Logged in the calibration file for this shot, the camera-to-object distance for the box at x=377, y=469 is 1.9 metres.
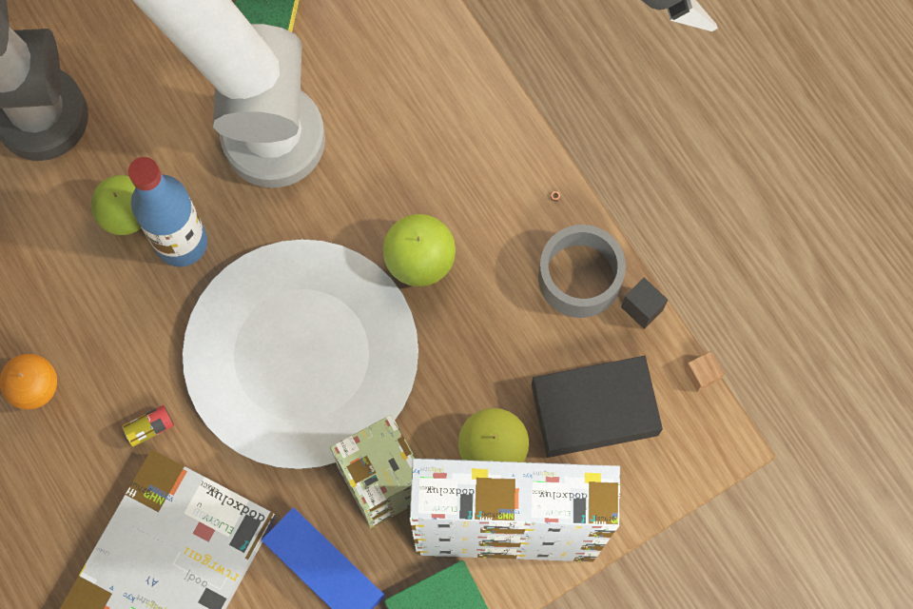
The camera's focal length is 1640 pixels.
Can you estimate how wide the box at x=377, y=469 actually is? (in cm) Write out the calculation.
Distance = 190.0 cm (as stated)
Edges: (349, 488), (411, 454)
Size in pixels = sqrt((411 - 349)**2 + (488 - 454)**2) = 71 px
Real size = distance * size in pixels / focal length = 190.0 * 71 / 1640 = 8.2 cm
